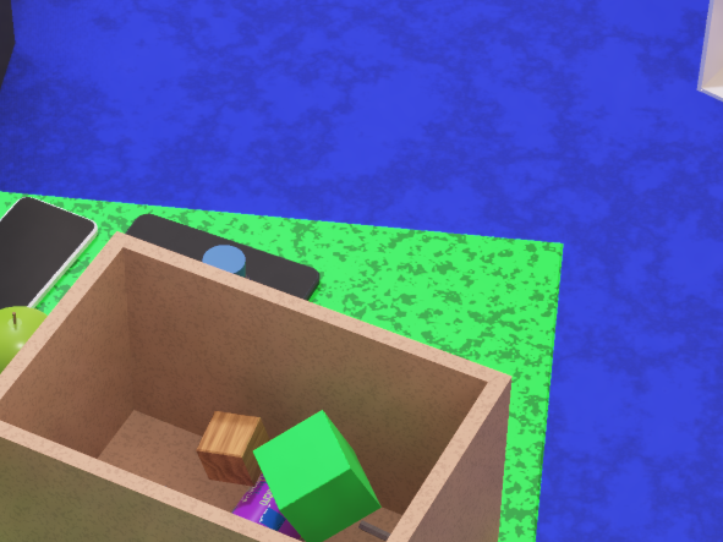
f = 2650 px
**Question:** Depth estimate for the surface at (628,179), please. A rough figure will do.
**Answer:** I'd estimate 3 m.

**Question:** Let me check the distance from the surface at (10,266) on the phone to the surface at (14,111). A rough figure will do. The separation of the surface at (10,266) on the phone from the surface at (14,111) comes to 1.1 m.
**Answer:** The stated value is 1.1 m.

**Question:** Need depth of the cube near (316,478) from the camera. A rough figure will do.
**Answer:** It's 1.8 m away.

